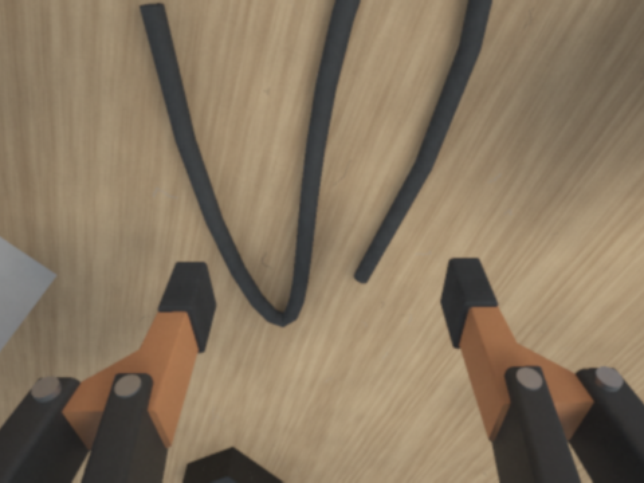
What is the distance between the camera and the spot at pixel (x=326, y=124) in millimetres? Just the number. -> 145
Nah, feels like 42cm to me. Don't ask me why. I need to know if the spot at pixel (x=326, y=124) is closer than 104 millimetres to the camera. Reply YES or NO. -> NO
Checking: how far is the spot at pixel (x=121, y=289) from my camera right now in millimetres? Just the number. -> 196
